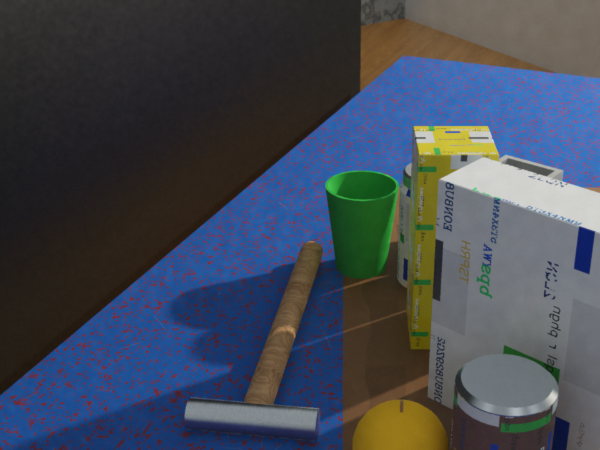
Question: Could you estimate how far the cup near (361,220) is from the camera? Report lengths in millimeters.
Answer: Roughly 1018 mm.

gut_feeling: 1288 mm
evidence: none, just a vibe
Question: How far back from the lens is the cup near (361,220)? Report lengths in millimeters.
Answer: 1018 mm from the camera.

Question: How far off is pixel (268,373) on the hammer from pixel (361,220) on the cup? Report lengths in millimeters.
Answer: Close to 225 mm.

